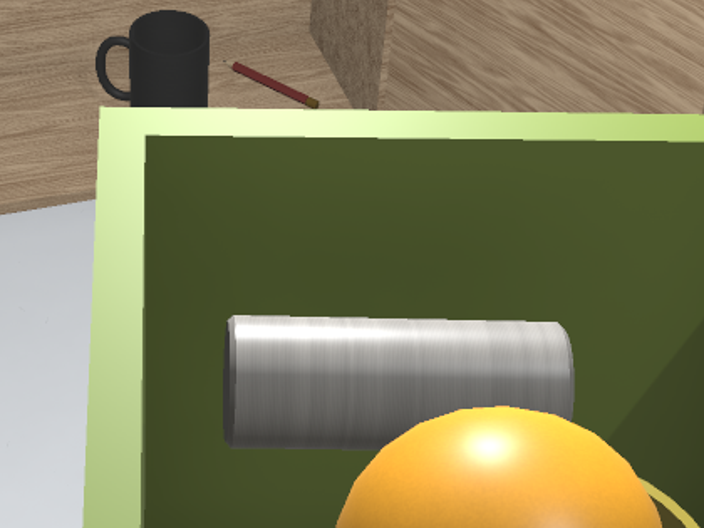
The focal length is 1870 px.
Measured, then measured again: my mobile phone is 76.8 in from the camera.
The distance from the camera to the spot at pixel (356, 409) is 17.7 in.
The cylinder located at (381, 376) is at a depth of 17.7 in.
